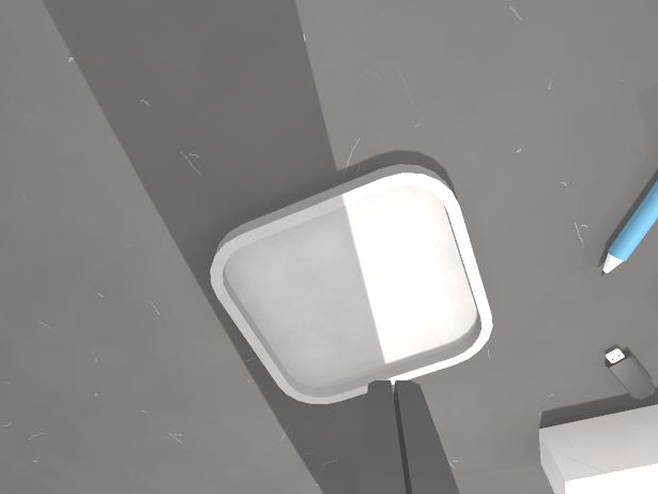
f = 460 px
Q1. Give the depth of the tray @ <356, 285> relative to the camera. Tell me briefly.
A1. Along the camera's viewing axis, the tray @ <356, 285> is 23.2cm out.

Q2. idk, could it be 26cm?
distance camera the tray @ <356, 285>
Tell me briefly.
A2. Measured from the camera, the tray @ <356, 285> is 23.2cm away.

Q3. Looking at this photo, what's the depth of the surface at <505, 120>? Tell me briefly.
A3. The distance between the lens and the surface at <505, 120> is 19.5cm.

